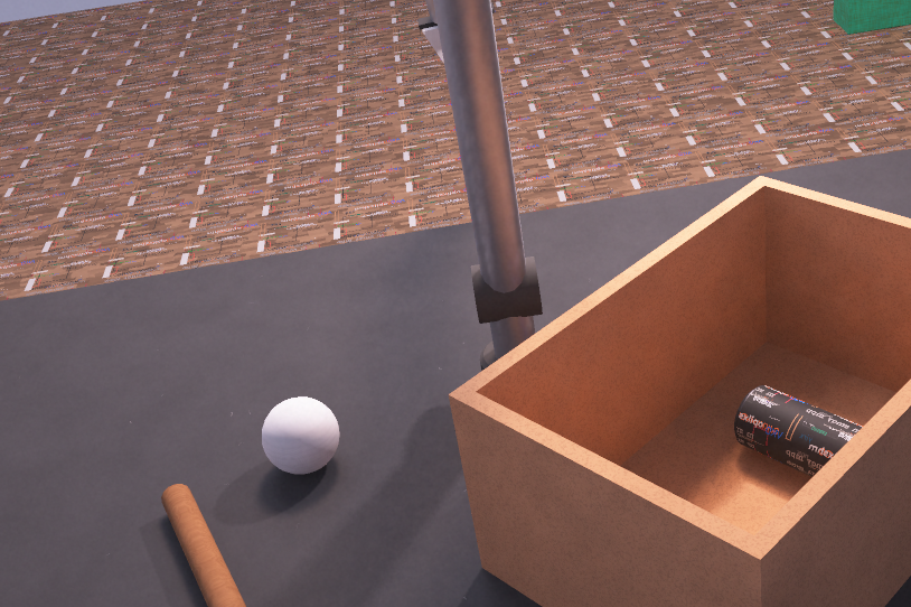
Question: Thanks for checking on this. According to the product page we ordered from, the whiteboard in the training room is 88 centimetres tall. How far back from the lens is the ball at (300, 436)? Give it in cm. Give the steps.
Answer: Actual size ≈ 6.4 cm
Endpoints: (262, 435), (338, 435)
Size in the image = 338 − 262 = 76 px
Focal length ≈ 1180 px
Depth = focal length × actual size ÷ size in the image = 1180 × 6.4 ÷ 76 = 99.4 cm
